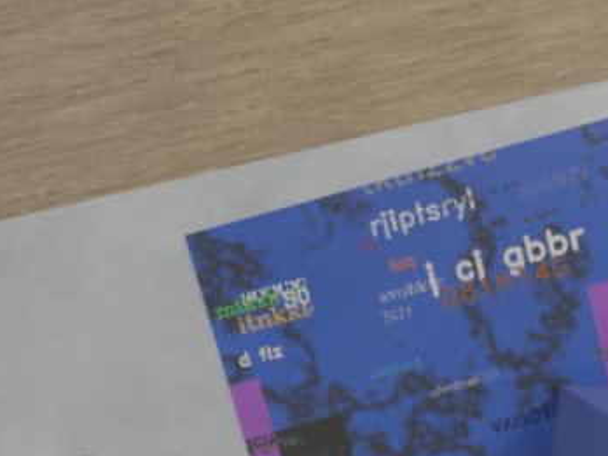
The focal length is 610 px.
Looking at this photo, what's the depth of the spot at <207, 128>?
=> 109.7 centimeters
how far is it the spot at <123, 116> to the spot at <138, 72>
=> 8.1 centimeters
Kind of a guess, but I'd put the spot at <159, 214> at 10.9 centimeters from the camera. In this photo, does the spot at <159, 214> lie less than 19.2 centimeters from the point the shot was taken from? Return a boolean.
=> false
